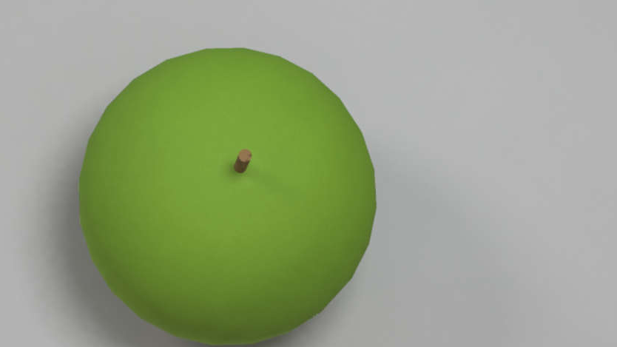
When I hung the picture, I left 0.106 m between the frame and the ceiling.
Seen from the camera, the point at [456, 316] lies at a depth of 0.459 m.
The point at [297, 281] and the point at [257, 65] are 0.045 m apart.
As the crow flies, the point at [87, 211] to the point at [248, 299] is 0.038 m.
